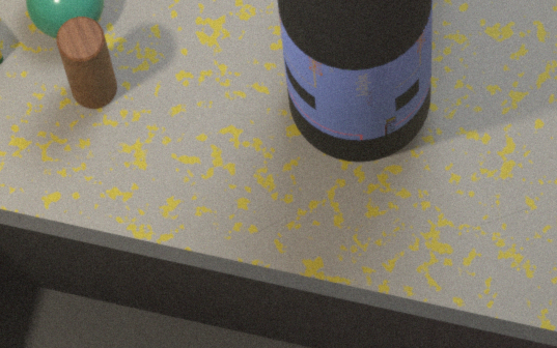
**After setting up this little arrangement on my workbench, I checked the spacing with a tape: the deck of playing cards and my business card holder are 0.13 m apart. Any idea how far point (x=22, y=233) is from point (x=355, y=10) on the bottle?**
0.25 m

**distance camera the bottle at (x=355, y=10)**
1.62 m, roughly.

